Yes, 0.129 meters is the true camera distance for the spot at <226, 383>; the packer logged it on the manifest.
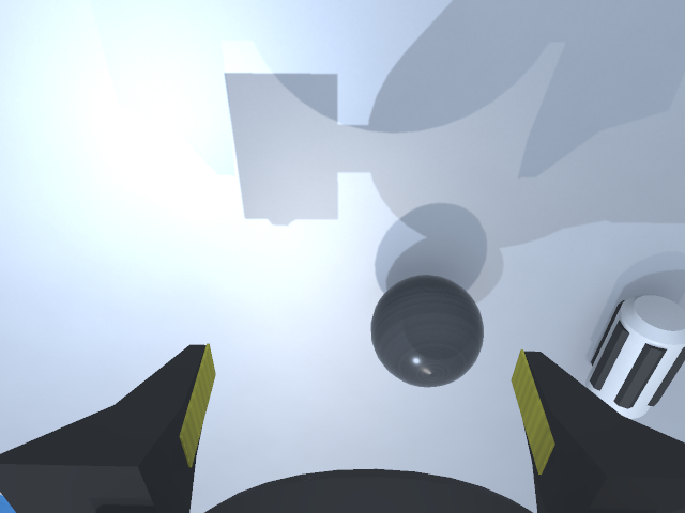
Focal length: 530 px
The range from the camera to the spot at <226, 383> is 0.129 meters.
